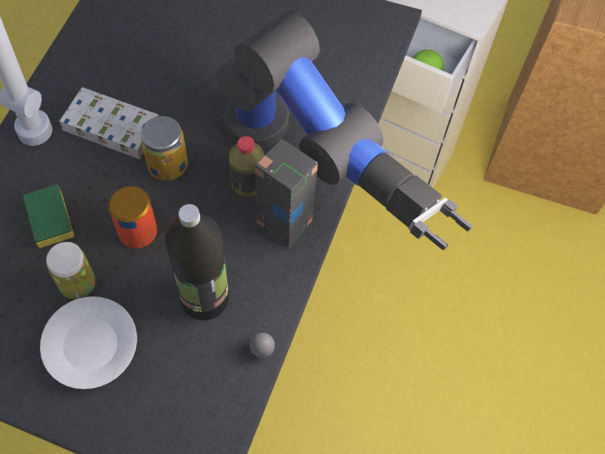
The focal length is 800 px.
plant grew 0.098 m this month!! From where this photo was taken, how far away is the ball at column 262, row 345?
Somewhere near 1.35 m.
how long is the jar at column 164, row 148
About 0.13 m, I think.
